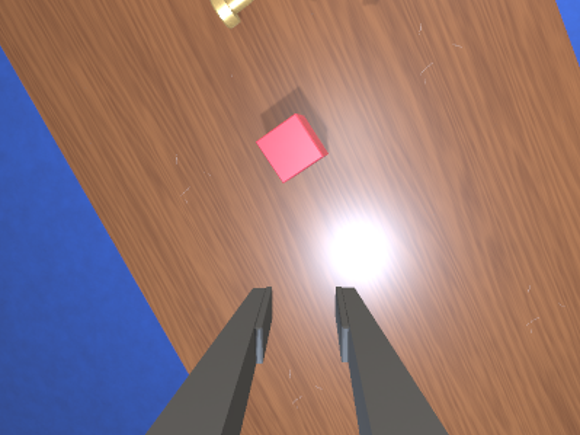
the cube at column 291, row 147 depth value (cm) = 32.2
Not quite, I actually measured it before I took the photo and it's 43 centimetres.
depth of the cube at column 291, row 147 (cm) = 43
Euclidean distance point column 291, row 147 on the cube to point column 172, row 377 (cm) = 203.9
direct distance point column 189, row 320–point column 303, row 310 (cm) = 18.8
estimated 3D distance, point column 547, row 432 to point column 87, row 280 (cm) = 214.6
